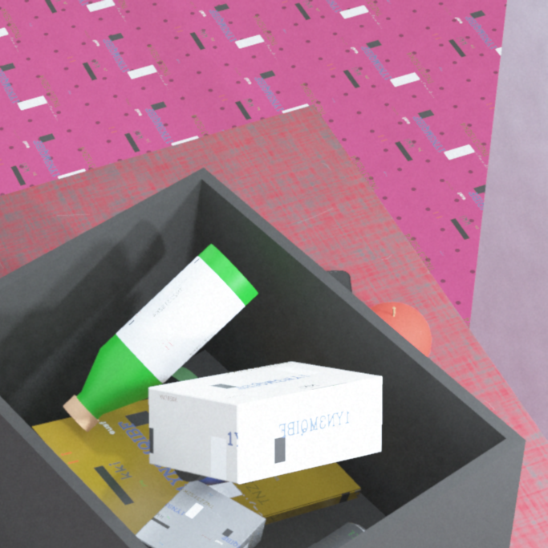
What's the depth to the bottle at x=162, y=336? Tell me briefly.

Roughly 1.74 m from the viewpoint.

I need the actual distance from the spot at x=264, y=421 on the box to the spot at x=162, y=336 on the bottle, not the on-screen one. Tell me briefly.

Looks like 0.19 m.

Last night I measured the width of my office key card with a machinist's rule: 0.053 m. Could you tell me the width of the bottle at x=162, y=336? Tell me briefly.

My estimate is 0.06 m.

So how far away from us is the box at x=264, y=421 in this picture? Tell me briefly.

Somewhere near 1.58 m.

